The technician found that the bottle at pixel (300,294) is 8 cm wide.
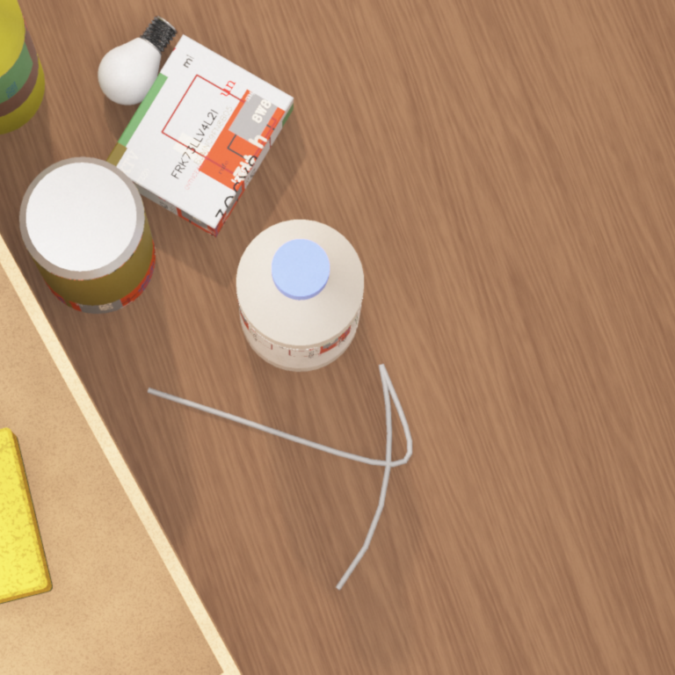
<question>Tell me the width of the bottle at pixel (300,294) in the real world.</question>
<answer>8 cm</answer>
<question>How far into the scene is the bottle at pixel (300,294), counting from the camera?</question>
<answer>163 cm</answer>
